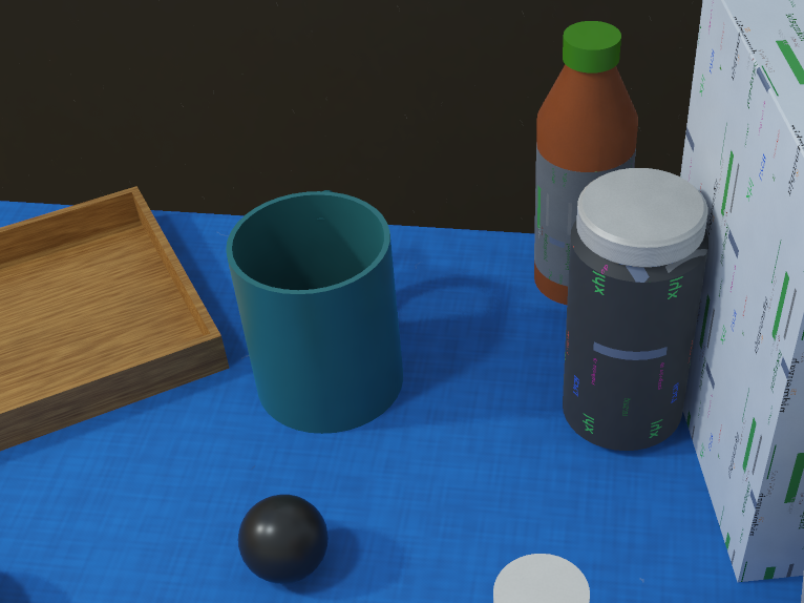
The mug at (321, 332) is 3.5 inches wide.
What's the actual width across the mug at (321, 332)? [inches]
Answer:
3.5 inches.
